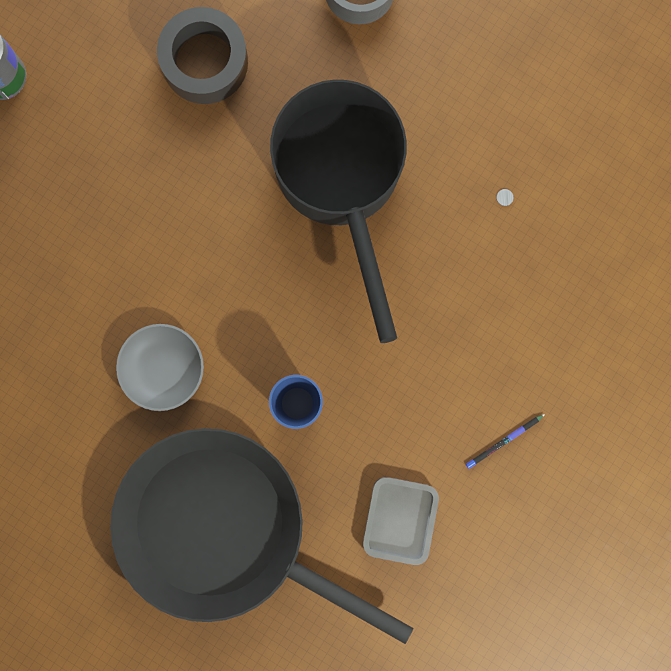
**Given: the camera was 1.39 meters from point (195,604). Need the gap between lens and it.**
1.39 meters.

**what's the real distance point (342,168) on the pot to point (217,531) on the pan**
About 0.47 meters.

